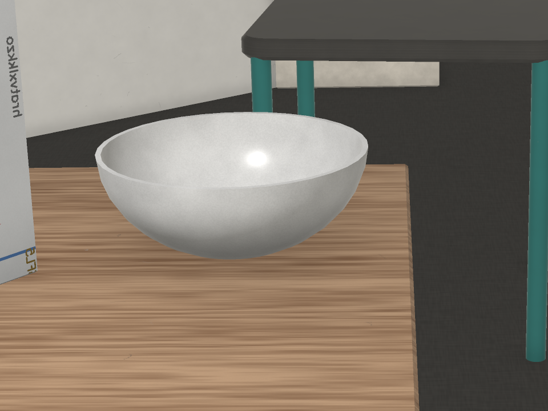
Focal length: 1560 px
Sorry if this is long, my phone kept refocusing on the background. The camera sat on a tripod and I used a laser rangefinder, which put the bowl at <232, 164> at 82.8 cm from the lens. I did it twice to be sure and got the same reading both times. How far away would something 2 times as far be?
165.6 cm
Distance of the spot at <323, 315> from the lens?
Approximately 68.5 cm
